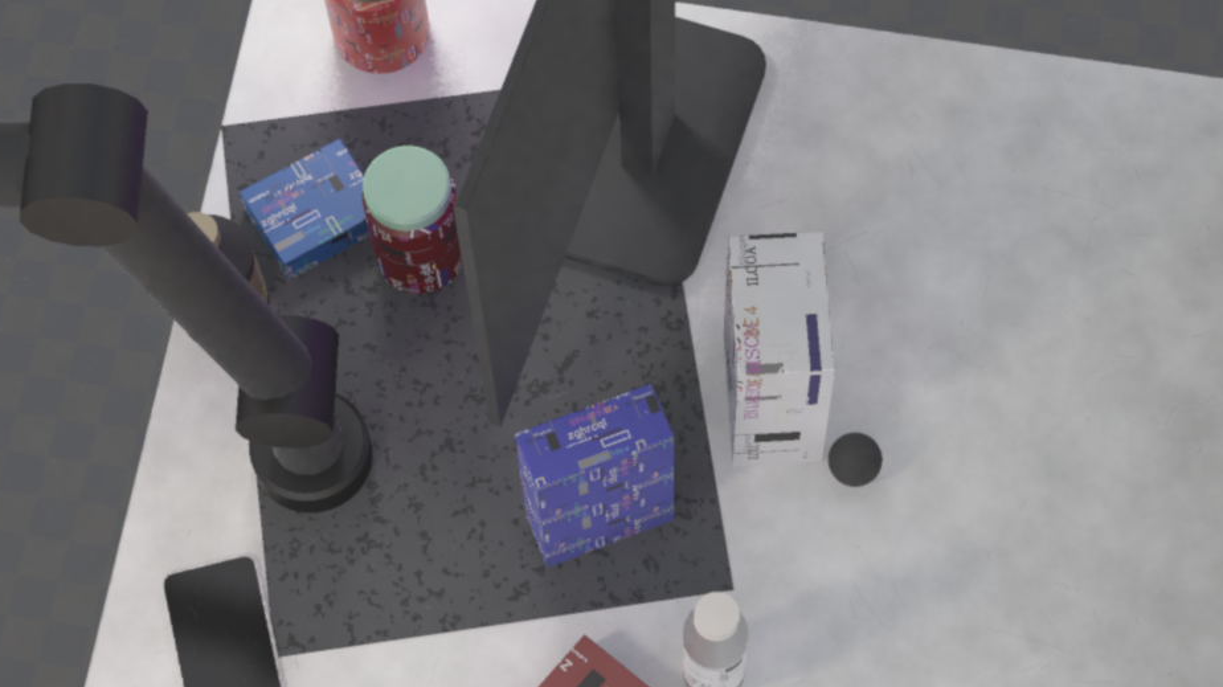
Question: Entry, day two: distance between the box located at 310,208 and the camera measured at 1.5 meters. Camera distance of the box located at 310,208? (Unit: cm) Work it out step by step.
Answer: Depth ≈ 150.0 cm (as stated)
There's nothing to calculate: the depth is 150.0 cm.
